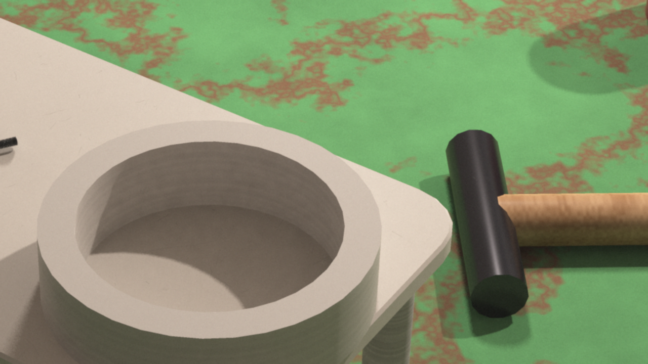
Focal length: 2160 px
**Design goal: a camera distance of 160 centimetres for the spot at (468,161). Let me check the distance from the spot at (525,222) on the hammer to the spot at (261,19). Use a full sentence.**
The distance from the spot at (525,222) on the hammer to the spot at (261,19) is 23.5 centimetres.

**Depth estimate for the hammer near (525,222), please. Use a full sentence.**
The camera is separated from the hammer near (525,222) by 102.3 centimetres.

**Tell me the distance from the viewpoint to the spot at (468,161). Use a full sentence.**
The range from the camera to the spot at (468,161) is 105 centimetres.

